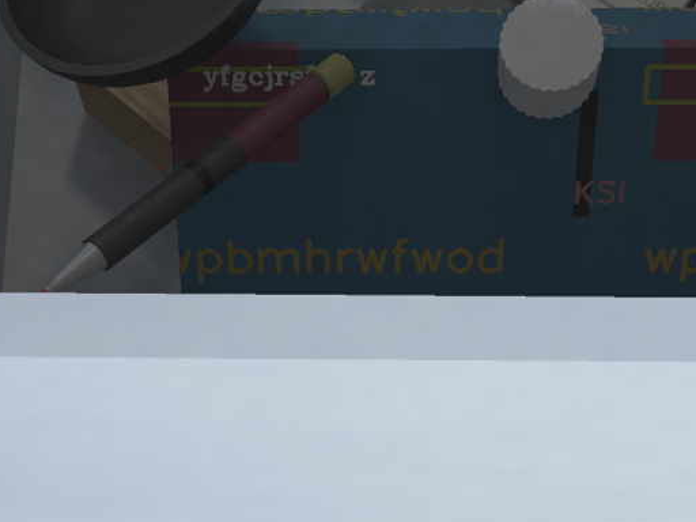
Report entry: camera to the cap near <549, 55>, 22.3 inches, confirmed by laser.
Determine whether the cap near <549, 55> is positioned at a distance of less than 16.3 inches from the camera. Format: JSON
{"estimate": false}
